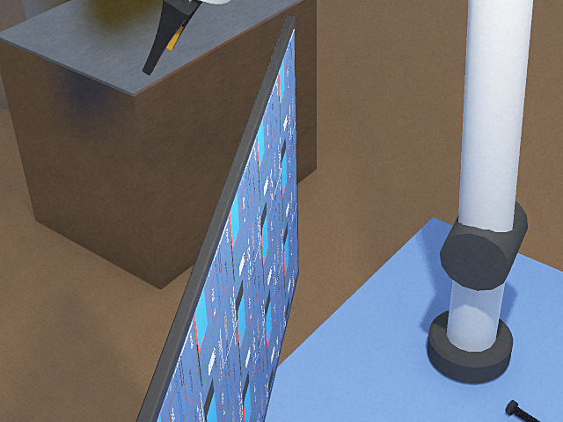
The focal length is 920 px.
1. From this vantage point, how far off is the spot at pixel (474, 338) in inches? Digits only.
41.9
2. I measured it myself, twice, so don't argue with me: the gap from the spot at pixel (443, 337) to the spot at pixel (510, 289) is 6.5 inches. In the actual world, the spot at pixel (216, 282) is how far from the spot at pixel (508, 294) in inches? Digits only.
27.4
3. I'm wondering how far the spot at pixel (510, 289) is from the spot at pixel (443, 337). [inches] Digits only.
6.5
